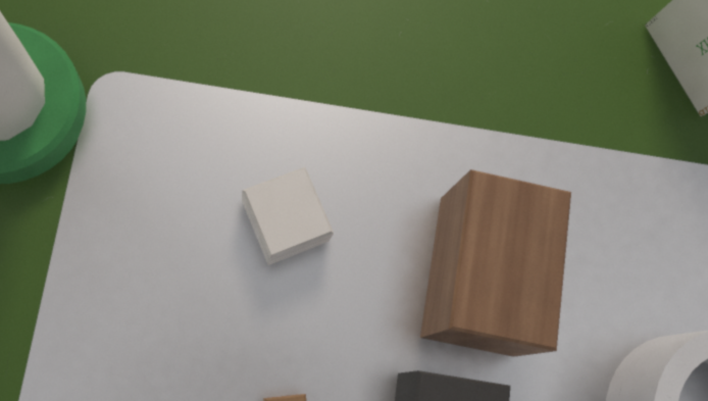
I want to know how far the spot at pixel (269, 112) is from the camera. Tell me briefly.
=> Close to 0.416 metres.
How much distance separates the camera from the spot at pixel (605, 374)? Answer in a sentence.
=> I'd estimate 0.406 metres.
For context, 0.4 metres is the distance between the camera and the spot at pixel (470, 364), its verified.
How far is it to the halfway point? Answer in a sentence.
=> That comes to 0.2 metres.
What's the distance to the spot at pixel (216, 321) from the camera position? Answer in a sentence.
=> That's 0.383 metres.
